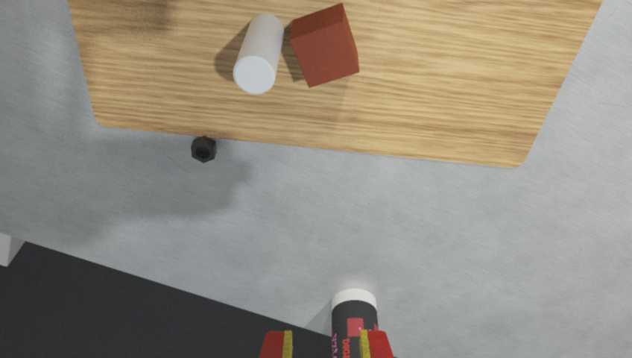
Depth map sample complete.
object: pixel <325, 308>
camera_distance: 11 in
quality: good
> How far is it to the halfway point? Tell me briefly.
That comes to 5.5 in.
